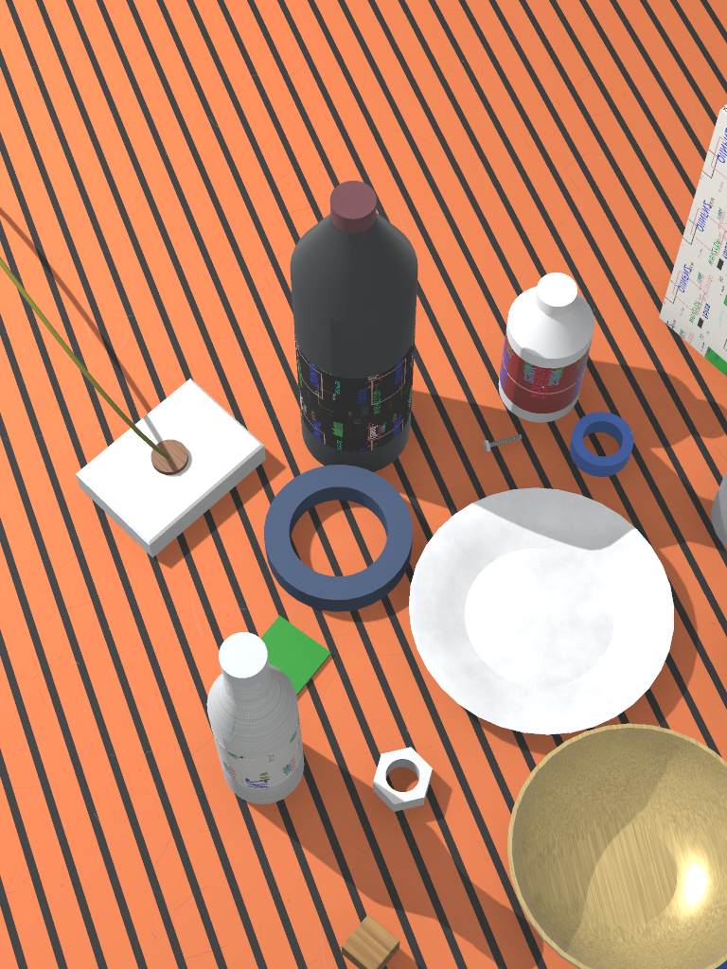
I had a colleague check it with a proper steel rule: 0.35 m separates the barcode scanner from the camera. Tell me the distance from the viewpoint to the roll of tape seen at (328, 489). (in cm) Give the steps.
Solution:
Actual span: about 11.3 cm
Endpoints: (264, 538), (412, 538)
Span in the image = 412 - 264 = 148 px
Focal length: about 1700 px
Distance = focal length * actual span / span in the image = 1700 * 11.3 / 148 = 129.8 cm
